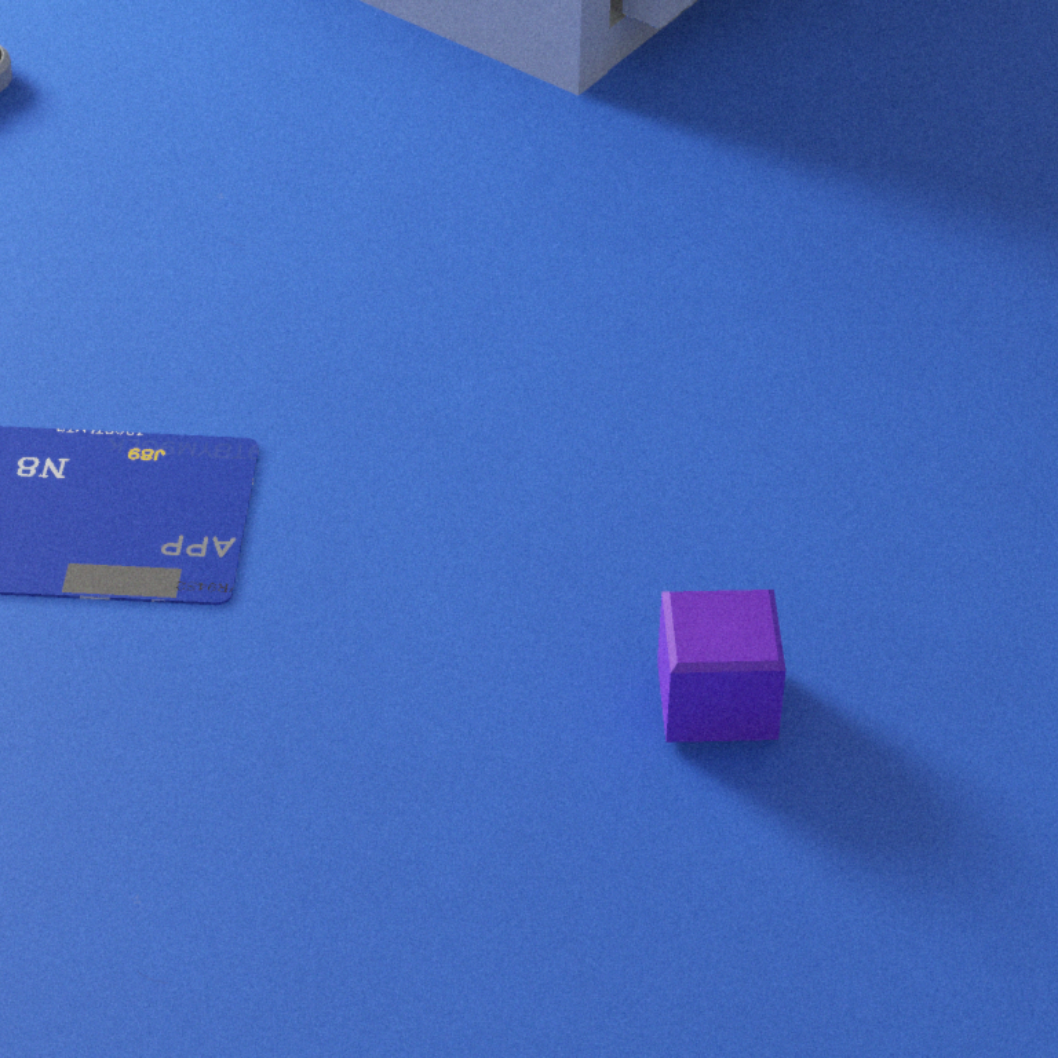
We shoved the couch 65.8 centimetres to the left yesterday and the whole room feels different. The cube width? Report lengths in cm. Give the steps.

Depth ≈ 60.6 cm
Edge pixels: (659, 667), (784, 664)
Apparent span = √((784 − 659)² + (667 − 664)²) = 125 px
Focal length ≈ 2970 px
True span = depth × apparent span / focal length = 60.6 × 125 / 2970 = 2.6 cm
